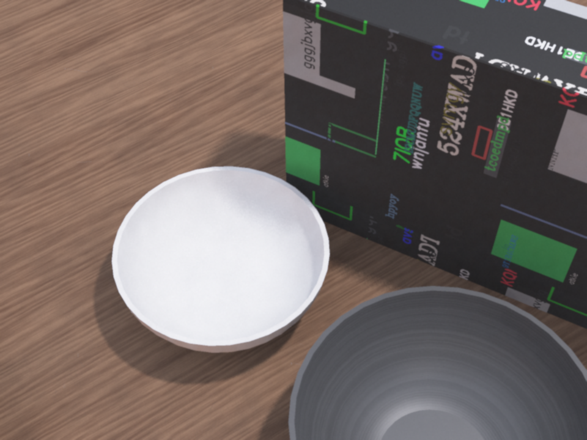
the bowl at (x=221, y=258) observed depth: 60.1 cm
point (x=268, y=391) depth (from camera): 54.9 cm
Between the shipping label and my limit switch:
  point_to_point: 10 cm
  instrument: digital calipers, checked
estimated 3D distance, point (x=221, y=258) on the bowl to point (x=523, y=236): 19.2 cm
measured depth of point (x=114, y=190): 64 cm
